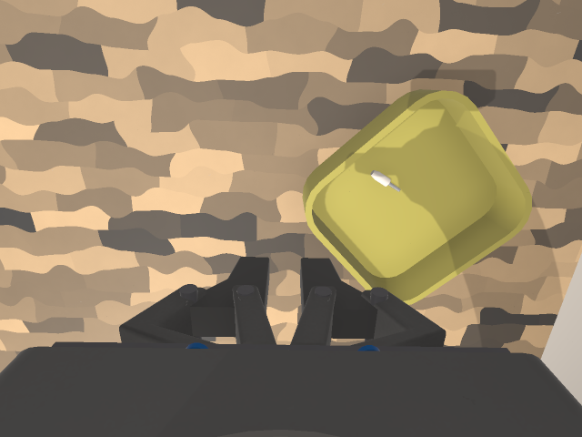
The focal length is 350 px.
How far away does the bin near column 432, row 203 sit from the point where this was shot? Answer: around 420 millimeters
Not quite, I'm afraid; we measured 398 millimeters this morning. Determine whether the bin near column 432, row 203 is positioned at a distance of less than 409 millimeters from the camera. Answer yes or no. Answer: yes
